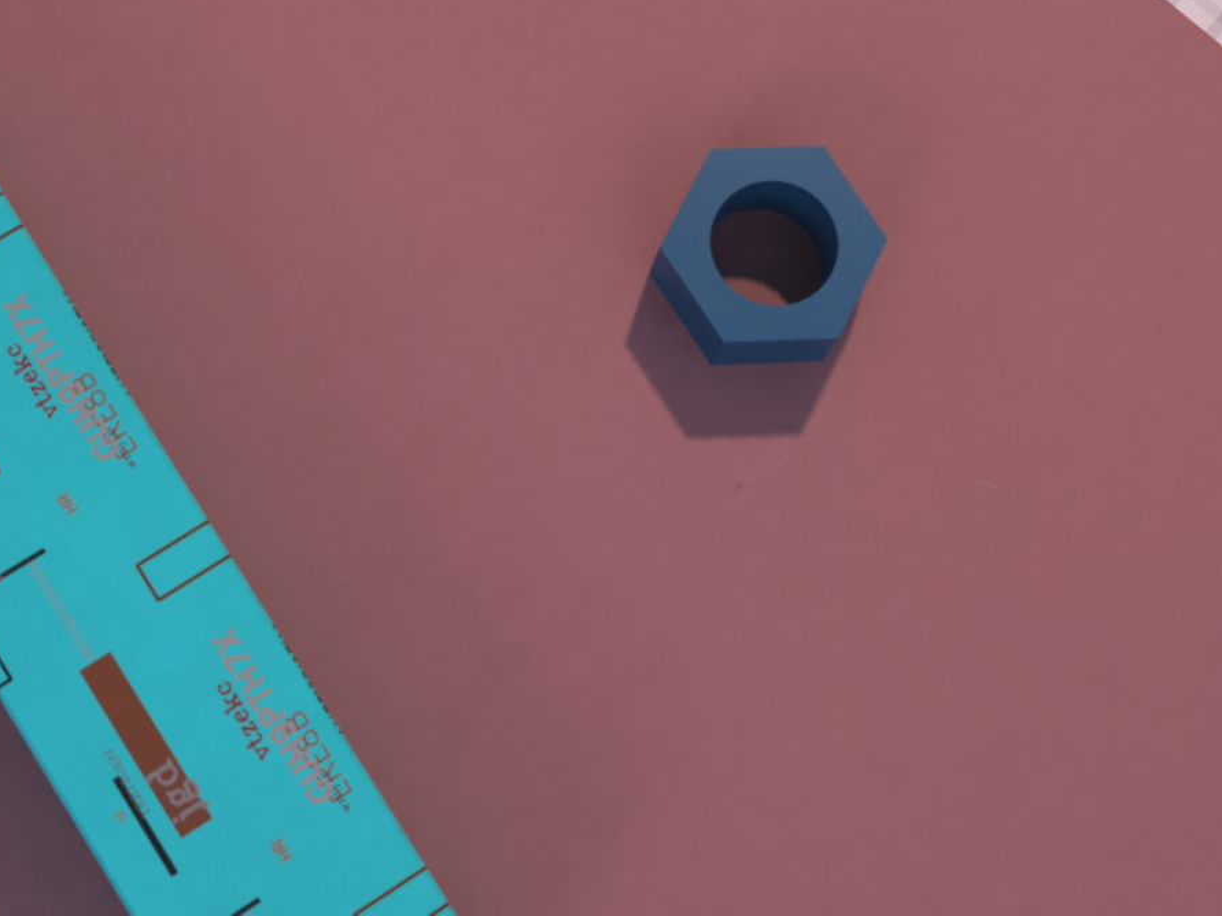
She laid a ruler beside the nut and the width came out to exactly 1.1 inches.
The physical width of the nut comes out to 1.1 inches.
